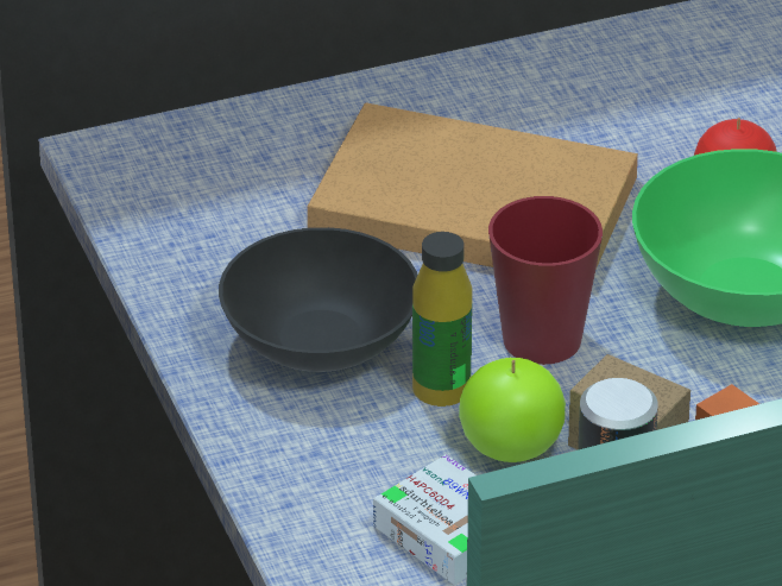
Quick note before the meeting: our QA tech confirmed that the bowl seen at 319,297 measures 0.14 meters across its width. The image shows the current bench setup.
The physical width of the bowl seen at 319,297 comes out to 0.14 meters.
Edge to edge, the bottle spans 0.04 meters.
